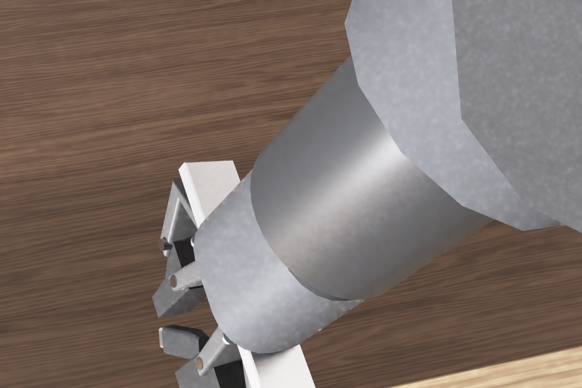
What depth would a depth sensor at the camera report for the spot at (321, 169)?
That's 19.7 cm.
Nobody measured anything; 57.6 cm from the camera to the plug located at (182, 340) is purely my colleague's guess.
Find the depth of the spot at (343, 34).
I'd say 215.9 cm.
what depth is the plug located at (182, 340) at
Around 30.7 cm.
